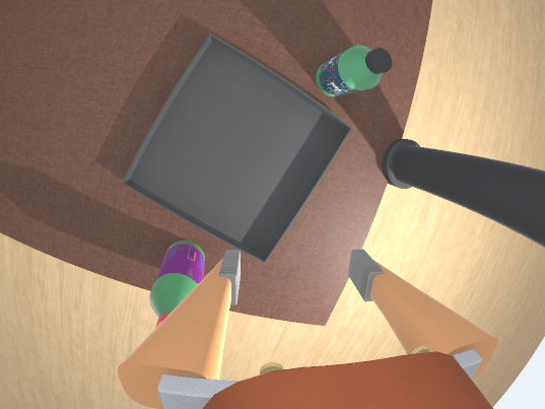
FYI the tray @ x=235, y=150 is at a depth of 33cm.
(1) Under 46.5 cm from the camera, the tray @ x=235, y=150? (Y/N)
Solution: Y
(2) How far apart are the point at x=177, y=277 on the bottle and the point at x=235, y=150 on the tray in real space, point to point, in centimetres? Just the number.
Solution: 15.9
